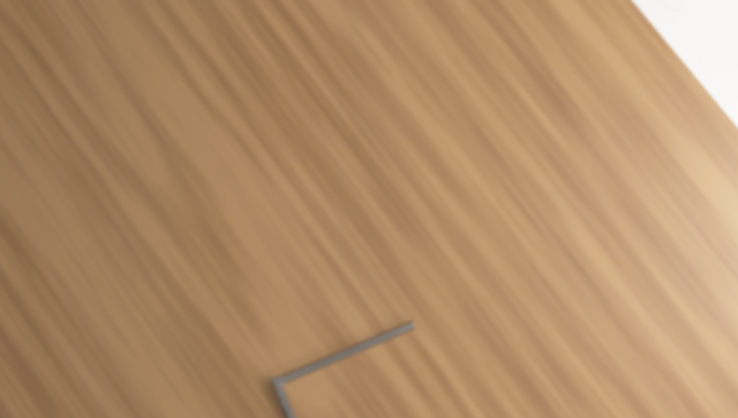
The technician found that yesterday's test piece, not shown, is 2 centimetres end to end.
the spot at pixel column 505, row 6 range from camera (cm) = 33.9
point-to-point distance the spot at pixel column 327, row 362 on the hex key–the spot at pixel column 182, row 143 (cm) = 9.8
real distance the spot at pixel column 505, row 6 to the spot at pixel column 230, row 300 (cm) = 14.8
